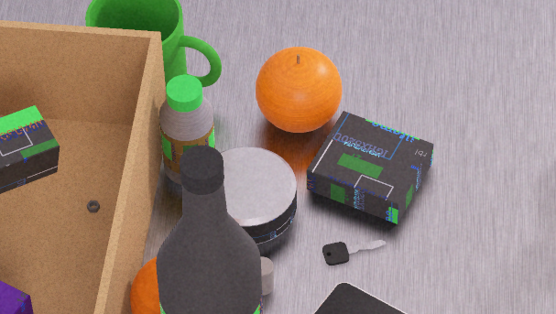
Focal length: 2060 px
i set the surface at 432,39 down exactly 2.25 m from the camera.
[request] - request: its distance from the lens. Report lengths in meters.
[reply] 2.25
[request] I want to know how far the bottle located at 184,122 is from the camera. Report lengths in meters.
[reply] 2.06
